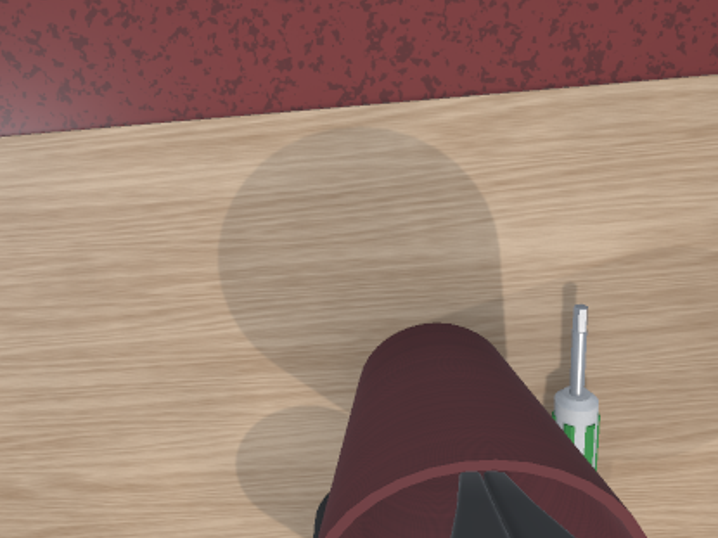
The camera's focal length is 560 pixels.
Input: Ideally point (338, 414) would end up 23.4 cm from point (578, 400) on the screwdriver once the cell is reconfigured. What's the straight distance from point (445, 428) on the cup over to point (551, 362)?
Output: About 10.4 cm.
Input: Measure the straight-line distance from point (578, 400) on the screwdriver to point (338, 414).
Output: Approximately 10 cm.
